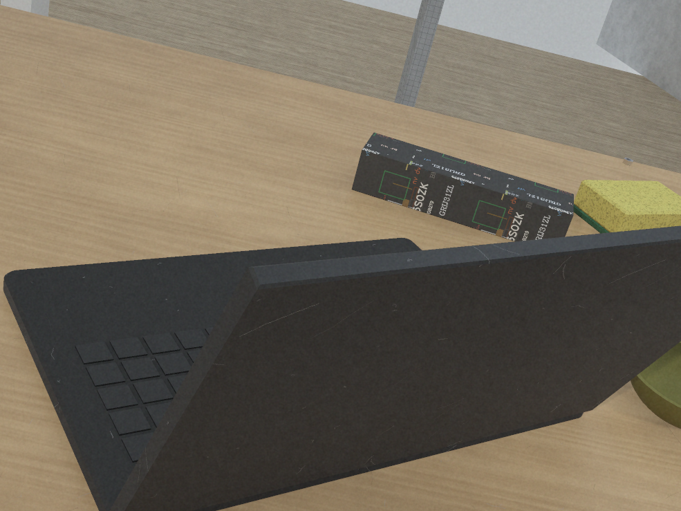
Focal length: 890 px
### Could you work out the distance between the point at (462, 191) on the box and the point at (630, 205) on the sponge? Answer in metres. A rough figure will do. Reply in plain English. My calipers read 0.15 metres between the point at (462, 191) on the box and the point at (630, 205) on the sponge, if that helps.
It comes to 0.15 metres.

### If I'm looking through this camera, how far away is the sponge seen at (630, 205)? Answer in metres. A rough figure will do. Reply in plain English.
The depth is 0.72 metres.

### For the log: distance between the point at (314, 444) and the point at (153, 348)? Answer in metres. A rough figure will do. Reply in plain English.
It comes to 0.12 metres.

